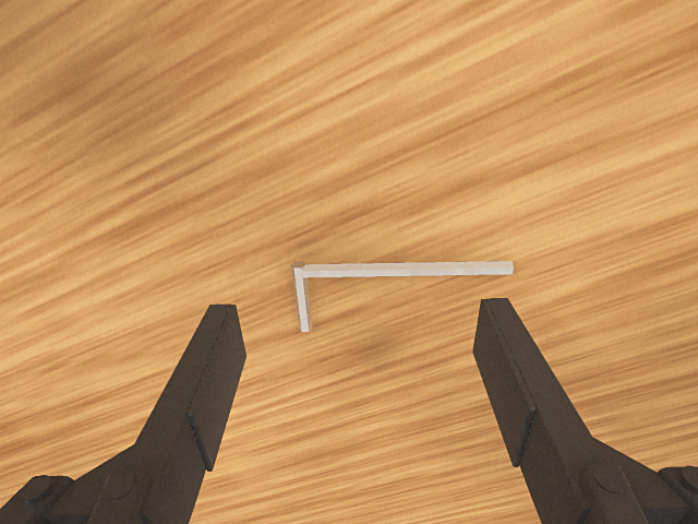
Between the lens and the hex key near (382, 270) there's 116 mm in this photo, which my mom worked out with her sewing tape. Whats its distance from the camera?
116 mm.
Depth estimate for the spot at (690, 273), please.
119 mm.
